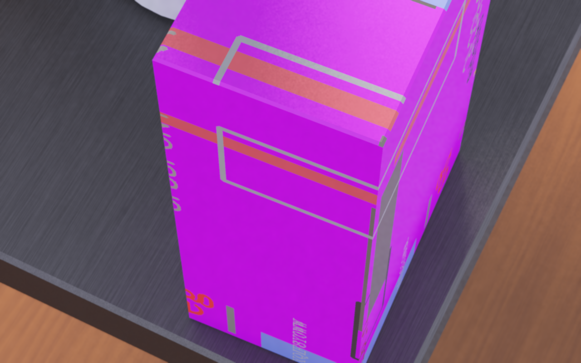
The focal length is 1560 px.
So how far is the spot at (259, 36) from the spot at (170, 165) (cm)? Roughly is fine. 6
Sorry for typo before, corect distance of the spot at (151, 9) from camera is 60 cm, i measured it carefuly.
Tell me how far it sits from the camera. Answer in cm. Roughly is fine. 60
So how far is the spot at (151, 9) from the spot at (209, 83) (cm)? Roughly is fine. 21
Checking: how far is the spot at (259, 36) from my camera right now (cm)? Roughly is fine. 40
